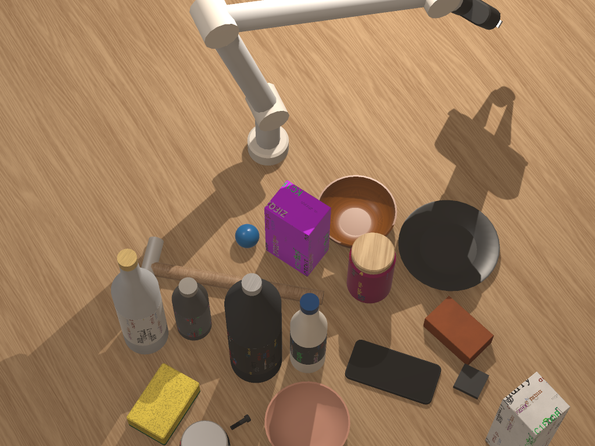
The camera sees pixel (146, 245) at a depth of 2.33 meters.
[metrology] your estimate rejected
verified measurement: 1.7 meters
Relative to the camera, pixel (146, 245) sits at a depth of 1.7 meters.
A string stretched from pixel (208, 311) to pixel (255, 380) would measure 0.1 meters.
